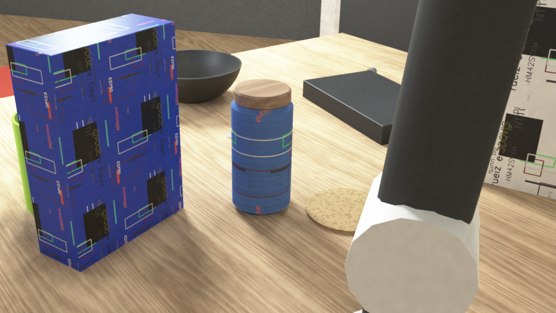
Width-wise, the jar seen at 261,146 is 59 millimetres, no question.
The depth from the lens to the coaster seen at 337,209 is 648 millimetres.
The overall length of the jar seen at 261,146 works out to 135 millimetres.
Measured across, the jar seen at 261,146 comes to 59 millimetres.
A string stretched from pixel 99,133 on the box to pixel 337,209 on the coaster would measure 254 millimetres.
